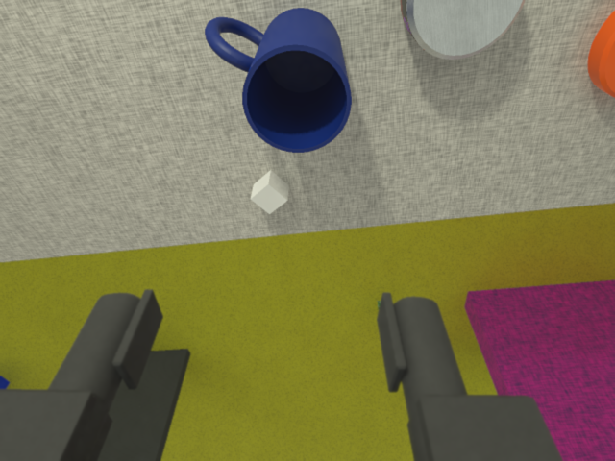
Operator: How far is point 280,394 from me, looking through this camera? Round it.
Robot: About 271 cm.
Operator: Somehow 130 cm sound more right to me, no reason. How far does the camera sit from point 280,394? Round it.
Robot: About 271 cm.
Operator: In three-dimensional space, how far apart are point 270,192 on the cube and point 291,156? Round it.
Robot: About 4 cm.
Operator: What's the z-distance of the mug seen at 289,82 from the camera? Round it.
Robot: About 33 cm.
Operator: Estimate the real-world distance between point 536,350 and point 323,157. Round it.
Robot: About 171 cm.
